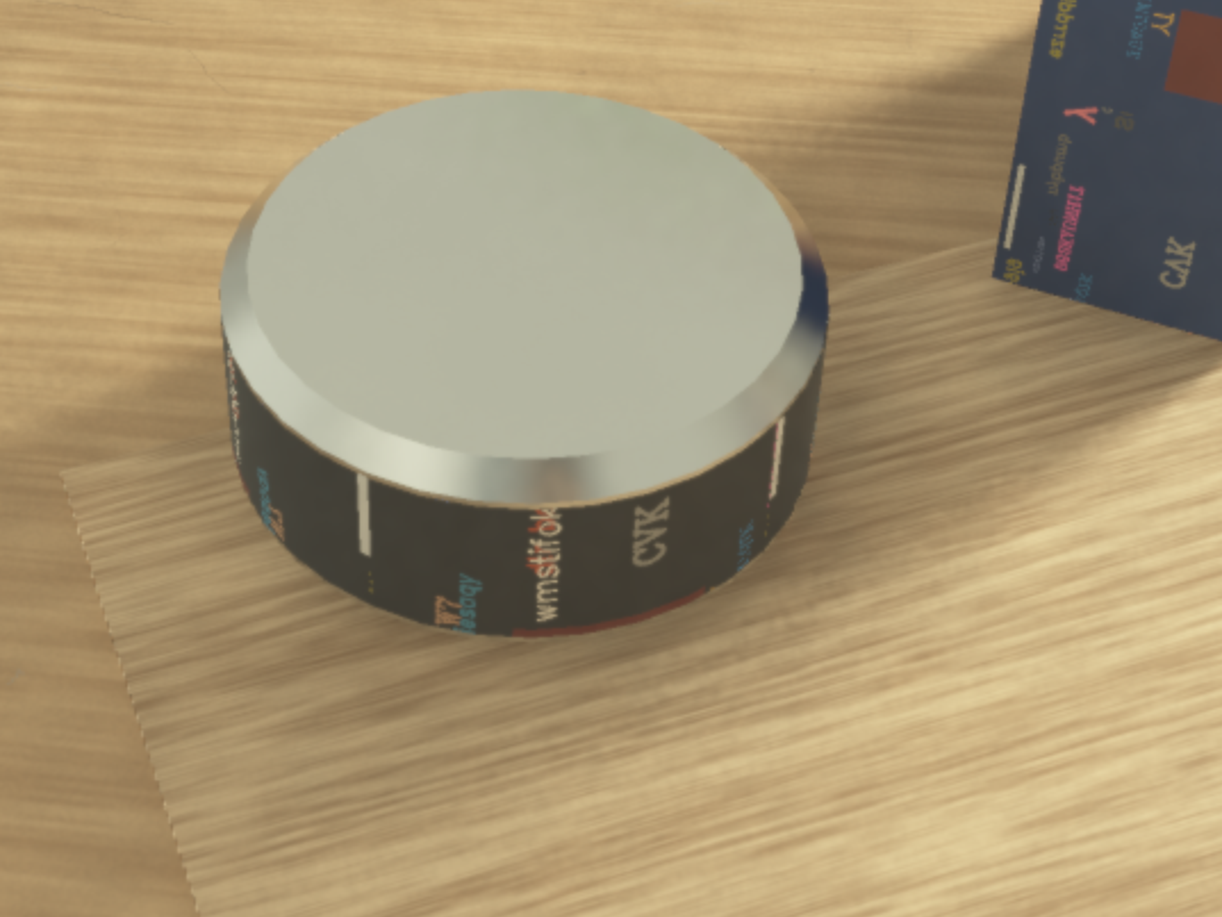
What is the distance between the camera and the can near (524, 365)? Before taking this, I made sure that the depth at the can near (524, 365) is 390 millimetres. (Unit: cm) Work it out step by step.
Distance from the camera = 39.0 cm, as given
No estimate is needed, so the answer is 39.0 cm.
